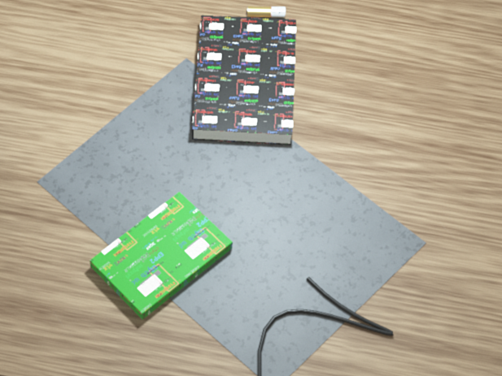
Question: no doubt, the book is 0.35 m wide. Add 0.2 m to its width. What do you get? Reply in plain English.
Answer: That would be 0.55 m.

